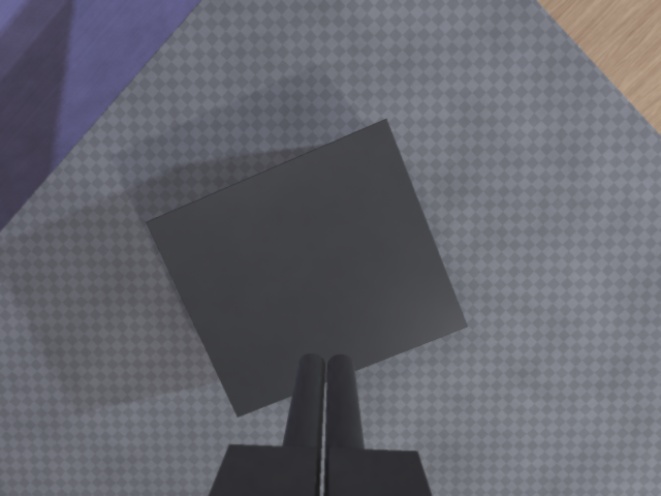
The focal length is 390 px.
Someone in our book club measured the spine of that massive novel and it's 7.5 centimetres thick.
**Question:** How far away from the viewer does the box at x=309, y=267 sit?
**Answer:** In camera coordinates, the box at x=309, y=267 has a depth of 28.7 centimetres.

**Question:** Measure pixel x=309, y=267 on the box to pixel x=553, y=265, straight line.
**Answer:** A string stretched from pixel x=309, y=267 on the box to pixel x=553, y=265 would measure 23.7 centimetres.

